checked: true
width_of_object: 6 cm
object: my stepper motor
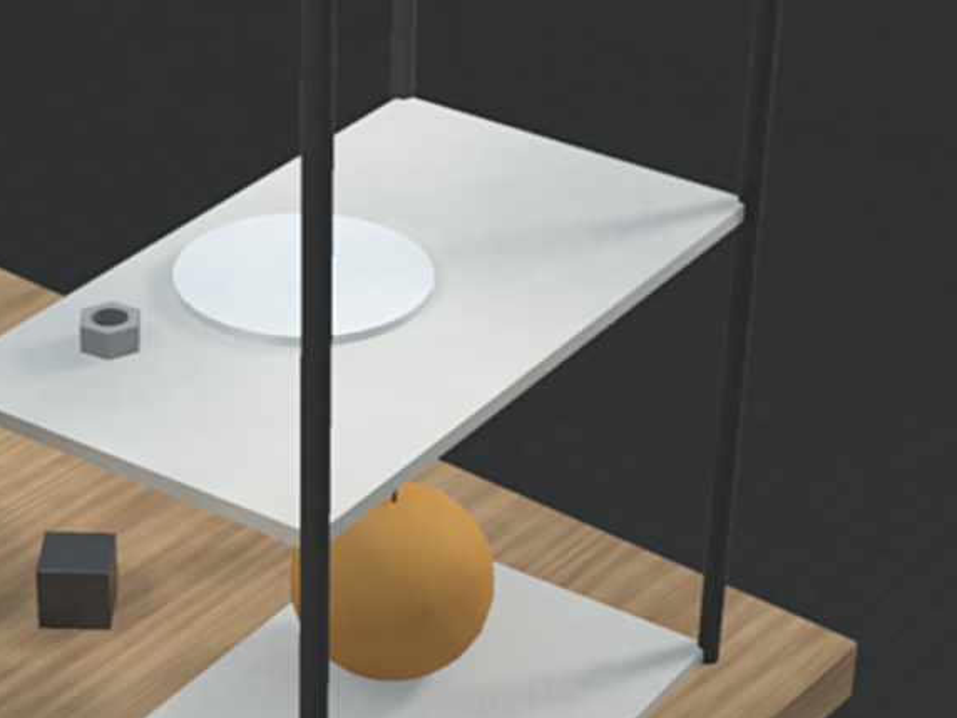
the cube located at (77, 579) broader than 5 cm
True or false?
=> False.
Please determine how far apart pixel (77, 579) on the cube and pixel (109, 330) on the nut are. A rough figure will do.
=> 24 cm.
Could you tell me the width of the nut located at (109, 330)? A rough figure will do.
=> 2 cm.
